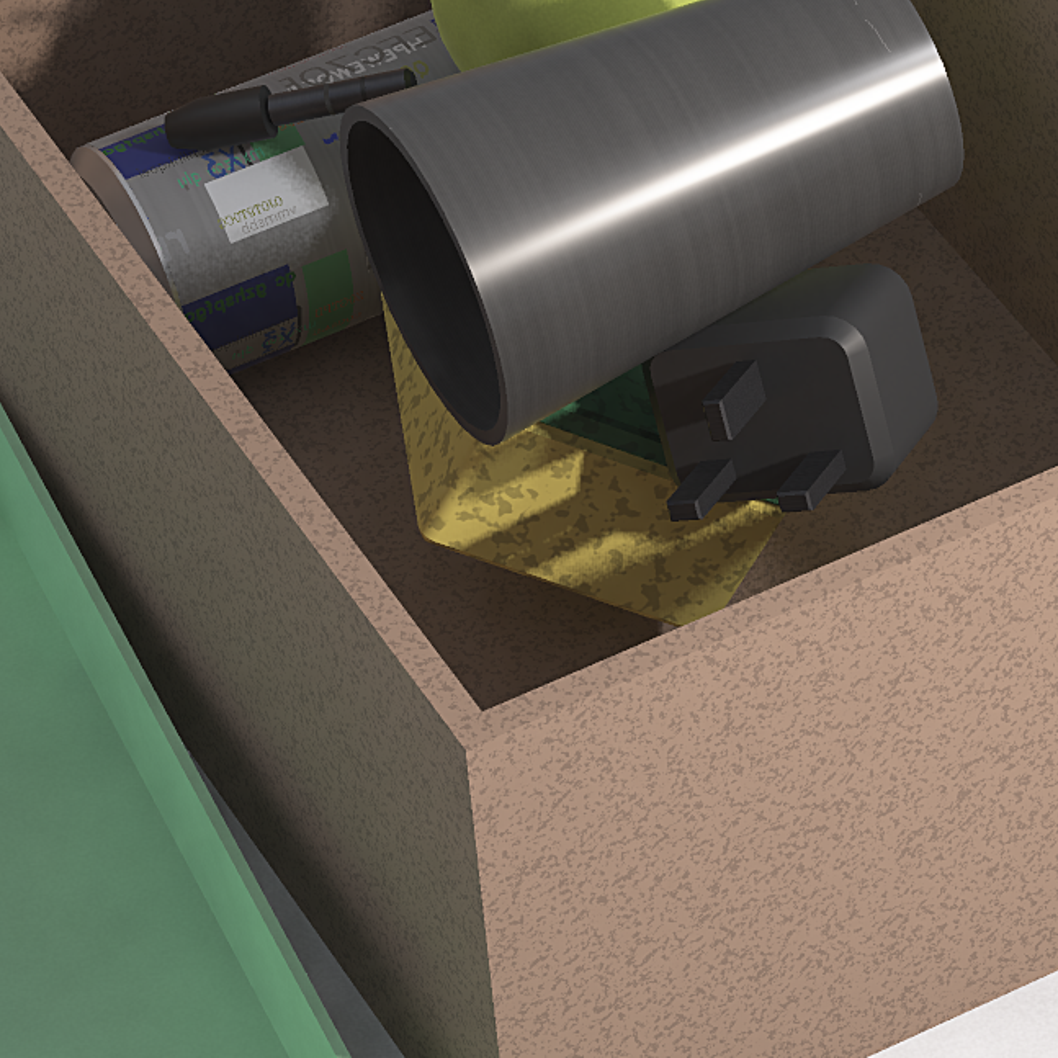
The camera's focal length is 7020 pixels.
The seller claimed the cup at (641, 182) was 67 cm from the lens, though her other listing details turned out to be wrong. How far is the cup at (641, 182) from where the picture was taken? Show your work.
Actual size ≈ 5.5 cm
Edge pixels: (590, 35), (728, 312)
Size in the image = √((728 - 590)² + (312 - 35)²) = 309 px
Depth = focal length × actual size / size in the image = 7020 × 5.5 / 309 = 125.0 cm
